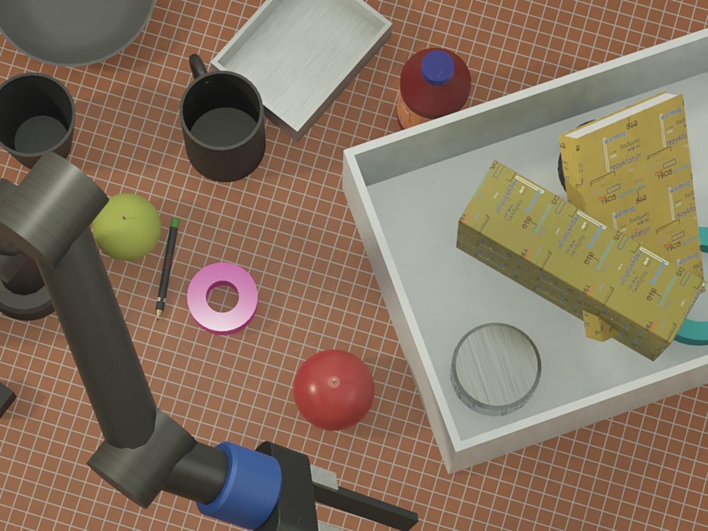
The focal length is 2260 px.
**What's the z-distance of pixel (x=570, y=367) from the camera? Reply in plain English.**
I'd say 2.17 m.

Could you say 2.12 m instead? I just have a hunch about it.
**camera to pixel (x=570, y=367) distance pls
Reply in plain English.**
About 2.17 m.

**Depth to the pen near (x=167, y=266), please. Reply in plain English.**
2.18 m or so.

